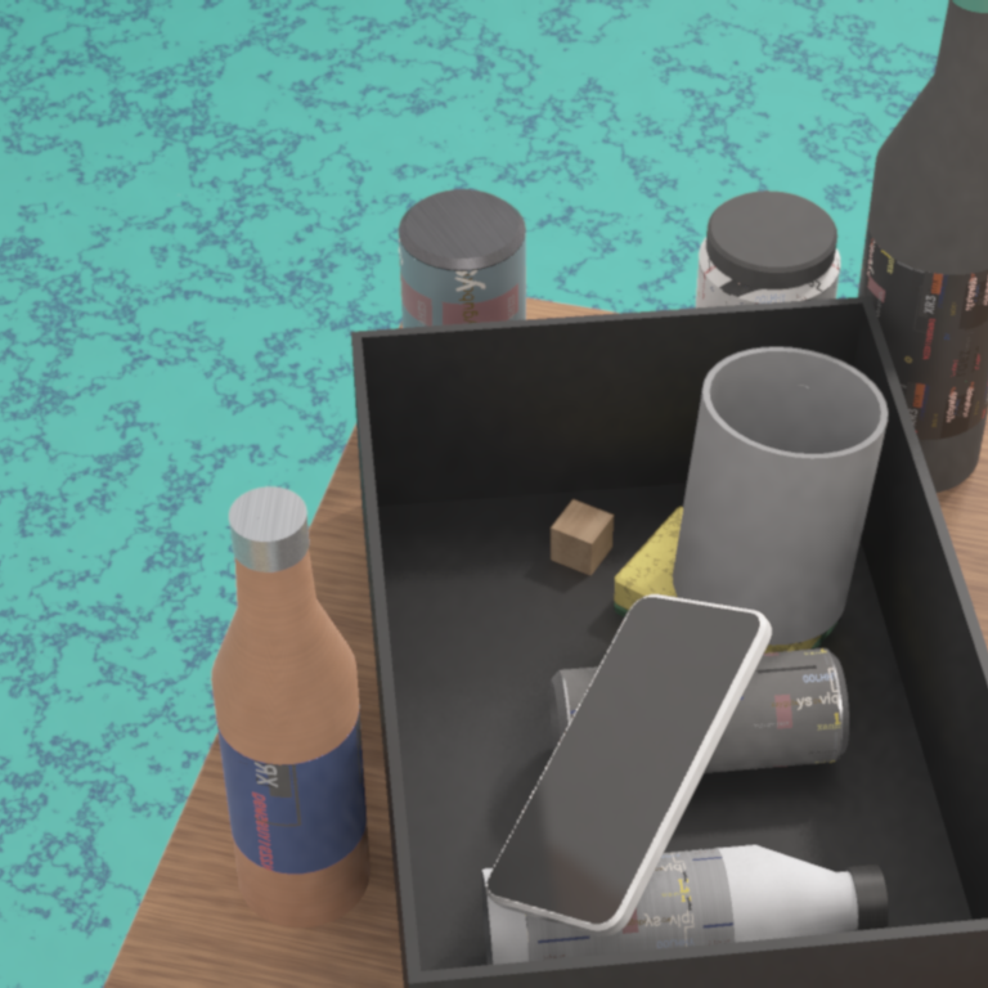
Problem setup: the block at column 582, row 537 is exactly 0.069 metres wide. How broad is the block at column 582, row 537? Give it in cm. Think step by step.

True size = 6.9 cm (as stated)
There's nothing to calculate: the width is 6.9 cm.
